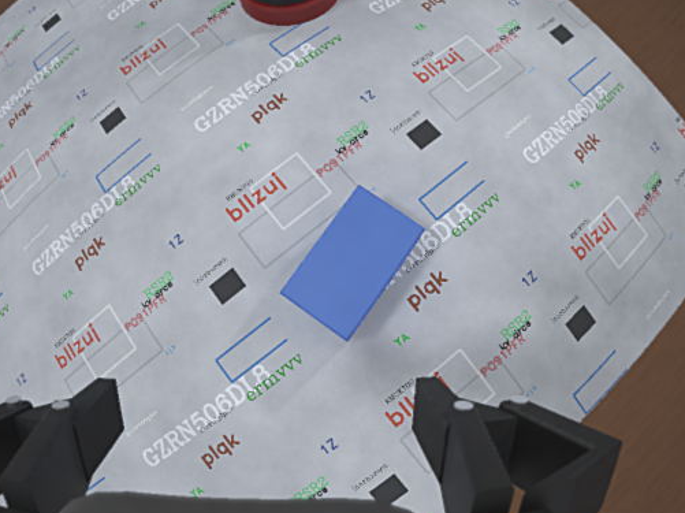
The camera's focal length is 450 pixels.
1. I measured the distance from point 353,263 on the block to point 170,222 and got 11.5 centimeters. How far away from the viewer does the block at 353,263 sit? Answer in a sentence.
It's 20.2 centimeters away.
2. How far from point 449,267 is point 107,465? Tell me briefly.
22.7 centimeters
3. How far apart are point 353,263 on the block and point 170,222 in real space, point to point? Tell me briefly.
Based on your figure, 11.5 centimeters.
